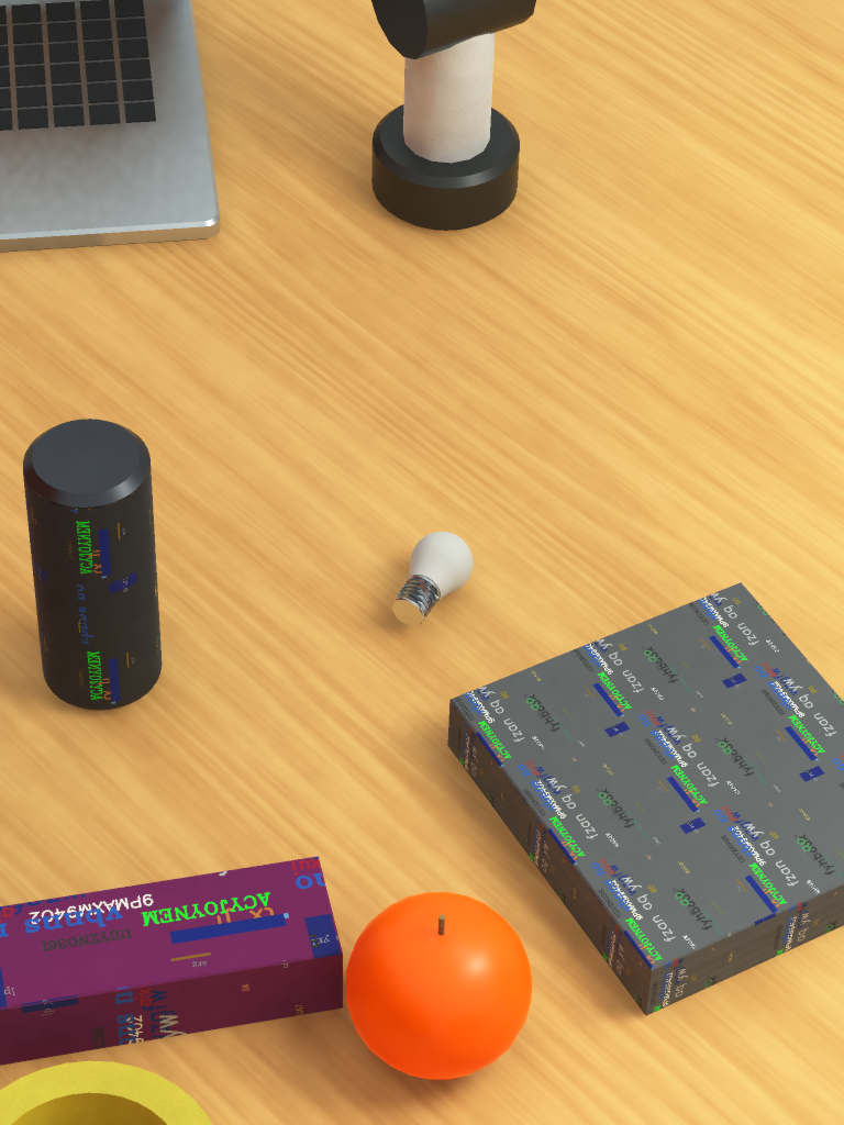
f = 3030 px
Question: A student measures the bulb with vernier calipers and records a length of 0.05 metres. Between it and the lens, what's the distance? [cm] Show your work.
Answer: Real span ≈ 5.0 cm (given)
Endpoints: (391, 608), (464, 541)
Span in pixels = √((464 - 391)² + (608 - 541)²) = 99 px
Distance = focal length · real span / span in pixels = 3030 · 5.0 / 99 = 153.0 cm
